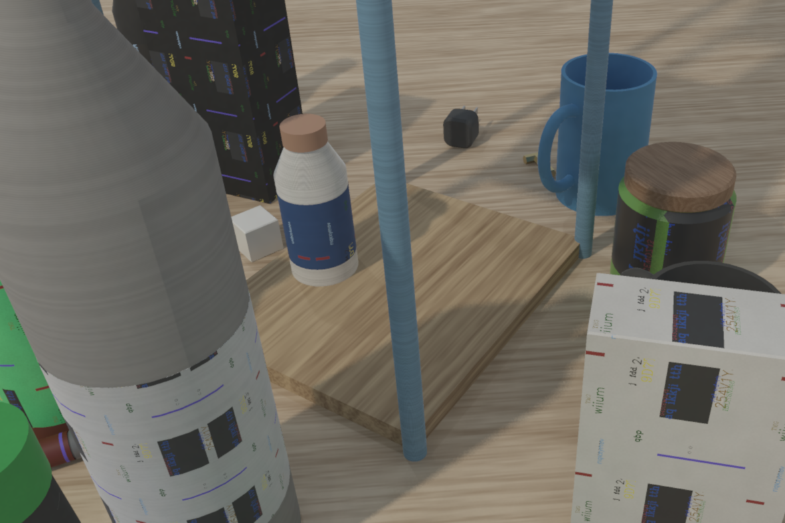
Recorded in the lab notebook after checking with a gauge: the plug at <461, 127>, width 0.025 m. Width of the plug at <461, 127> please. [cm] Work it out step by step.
True size ≈ 2.5 cm, as given
So the width is 2.5 cm.
